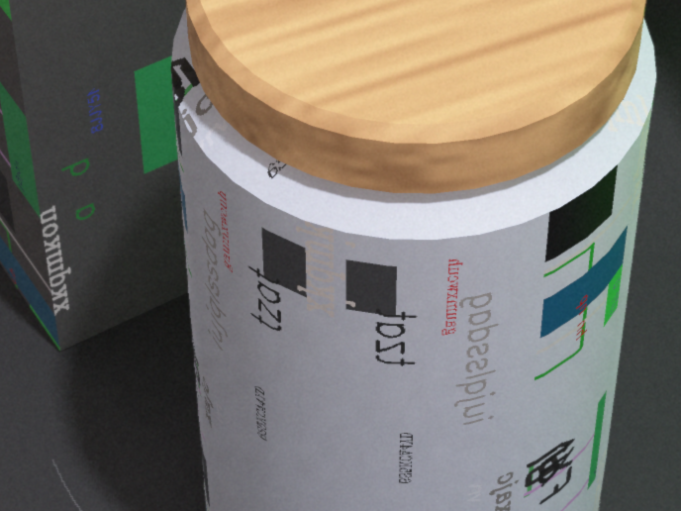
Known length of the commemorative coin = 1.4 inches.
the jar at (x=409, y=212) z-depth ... 14.4 inches.
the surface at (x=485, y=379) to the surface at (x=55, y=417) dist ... 5.6 inches.
